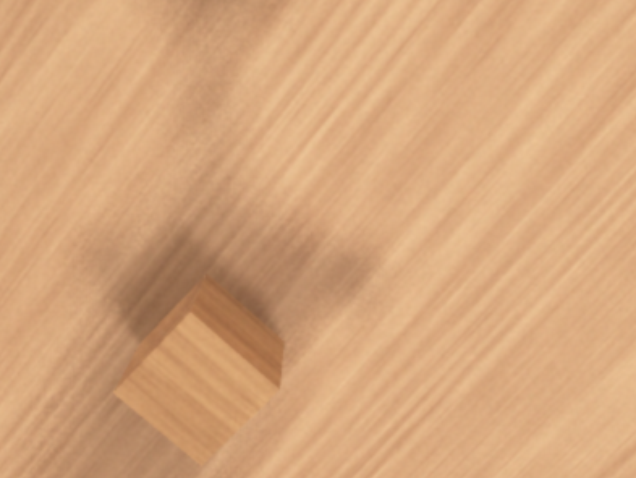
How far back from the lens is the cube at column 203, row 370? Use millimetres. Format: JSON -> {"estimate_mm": 247}
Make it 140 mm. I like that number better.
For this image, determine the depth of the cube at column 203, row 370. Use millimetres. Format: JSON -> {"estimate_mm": 247}
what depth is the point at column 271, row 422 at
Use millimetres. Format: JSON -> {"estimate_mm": 296}
